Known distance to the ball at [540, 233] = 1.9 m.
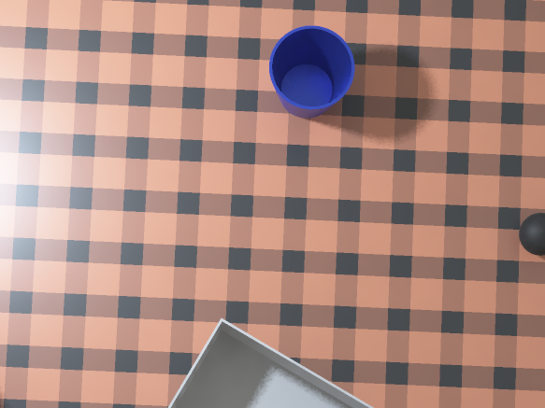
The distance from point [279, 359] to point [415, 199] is 0.2 m.
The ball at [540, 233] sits 1.9 m from the camera.
